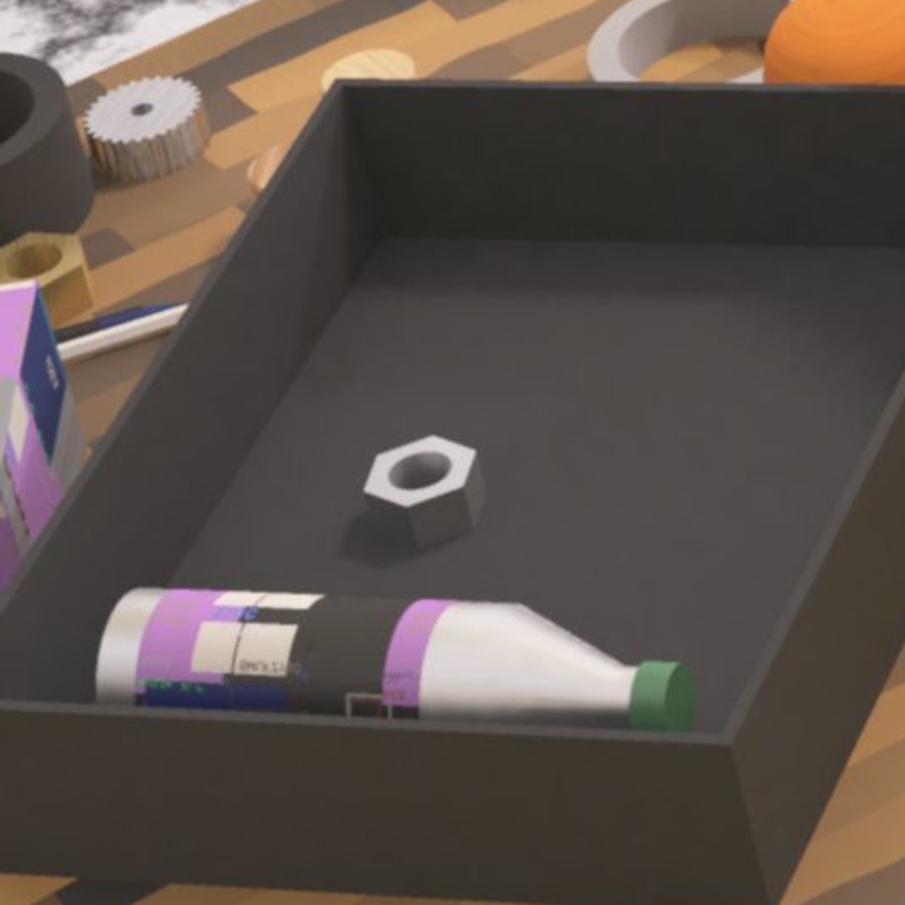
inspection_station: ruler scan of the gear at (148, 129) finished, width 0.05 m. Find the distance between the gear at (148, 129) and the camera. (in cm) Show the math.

Actual span = 5.0 cm (your figure)
Edges: (90, 145), (205, 113)
Span in the image = sqrt((205 - 90)**2 + (145 - 113)**2) = 119 px
Focal length ~ 6850 px
Distance = focal length * actual span / span in the image = 6850 * 5.0 / 119 = 287.8 cm
